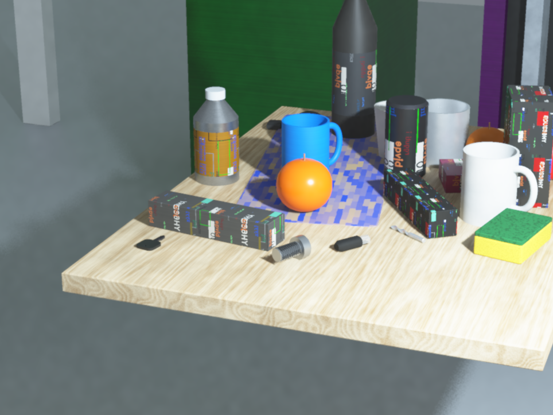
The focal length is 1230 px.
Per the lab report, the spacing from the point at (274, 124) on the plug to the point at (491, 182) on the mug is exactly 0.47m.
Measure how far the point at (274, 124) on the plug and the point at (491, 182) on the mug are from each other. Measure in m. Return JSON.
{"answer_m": 0.47}
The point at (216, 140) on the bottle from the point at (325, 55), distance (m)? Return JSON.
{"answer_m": 1.34}
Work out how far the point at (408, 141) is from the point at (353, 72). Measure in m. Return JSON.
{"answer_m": 0.2}
